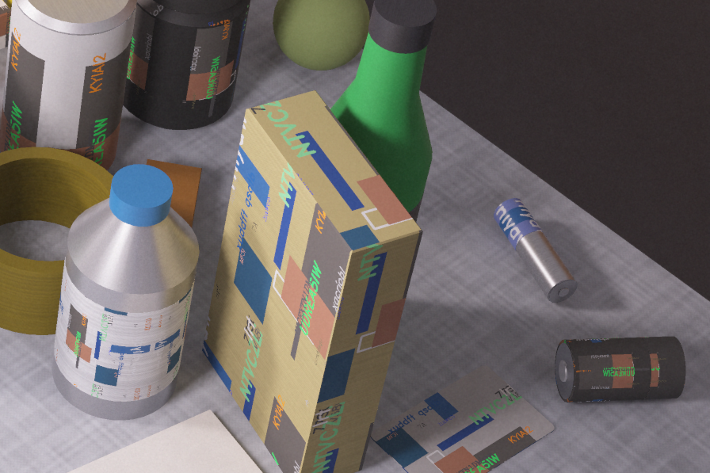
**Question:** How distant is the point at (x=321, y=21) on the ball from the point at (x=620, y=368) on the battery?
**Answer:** Straight line: 0.9 ft.

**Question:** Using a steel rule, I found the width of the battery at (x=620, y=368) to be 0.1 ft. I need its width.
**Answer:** According to the information above, 0.1 ft.

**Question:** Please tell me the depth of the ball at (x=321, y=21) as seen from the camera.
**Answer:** 4.7 ft from the camera.

